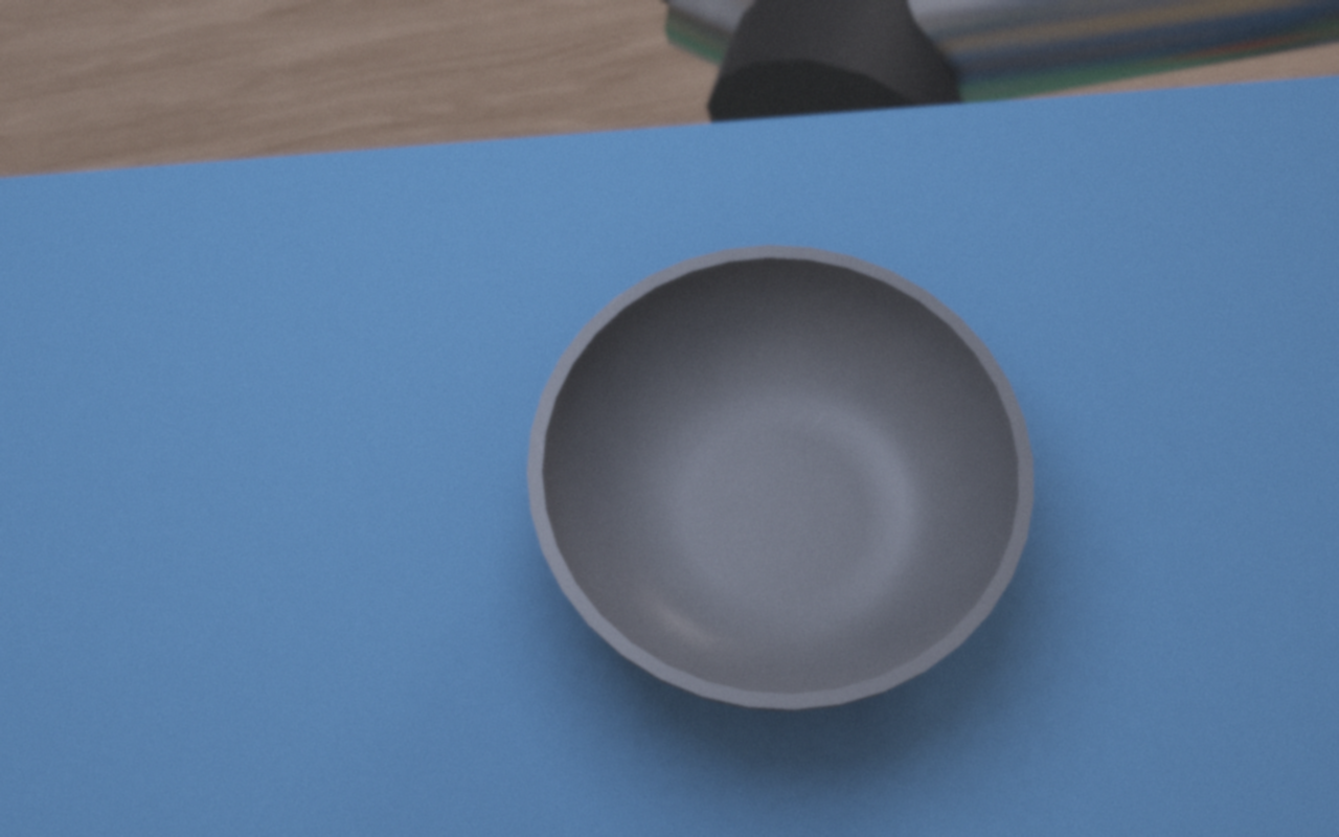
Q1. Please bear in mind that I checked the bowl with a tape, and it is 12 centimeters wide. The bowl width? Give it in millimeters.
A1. 120 millimeters

